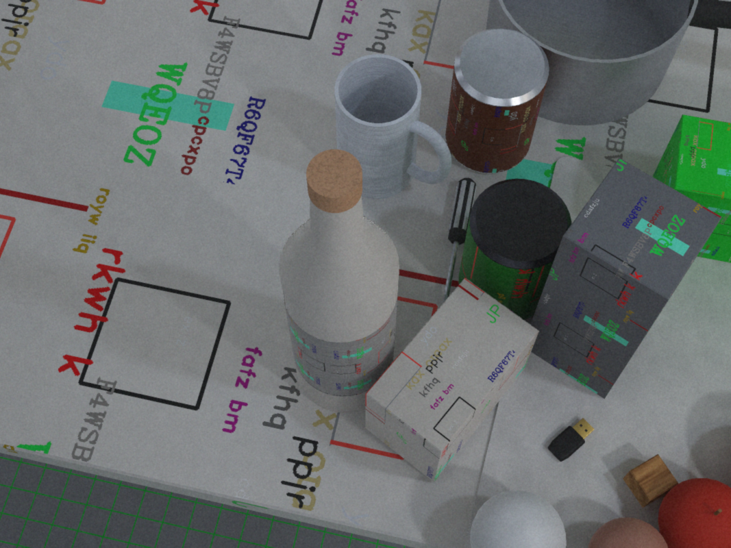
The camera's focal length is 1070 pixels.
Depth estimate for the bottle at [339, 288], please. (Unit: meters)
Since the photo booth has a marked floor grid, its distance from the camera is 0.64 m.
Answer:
0.64 m.
